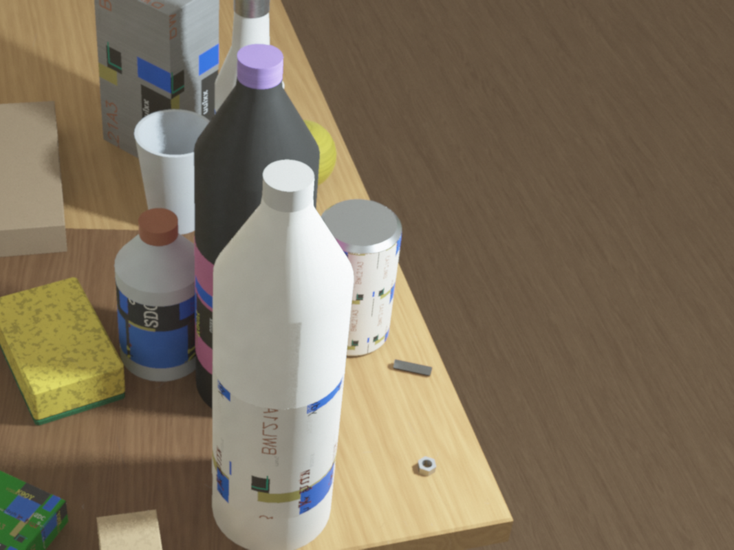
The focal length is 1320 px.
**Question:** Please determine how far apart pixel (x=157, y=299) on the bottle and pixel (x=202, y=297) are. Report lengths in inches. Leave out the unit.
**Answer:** 1.8

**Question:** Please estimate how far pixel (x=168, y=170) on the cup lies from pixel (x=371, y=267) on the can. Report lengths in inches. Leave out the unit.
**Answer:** 8.7

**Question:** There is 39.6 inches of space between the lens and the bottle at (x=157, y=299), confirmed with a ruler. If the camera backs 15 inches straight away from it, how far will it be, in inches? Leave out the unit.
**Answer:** 54.6

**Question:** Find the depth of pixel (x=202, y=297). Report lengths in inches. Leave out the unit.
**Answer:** 38.6

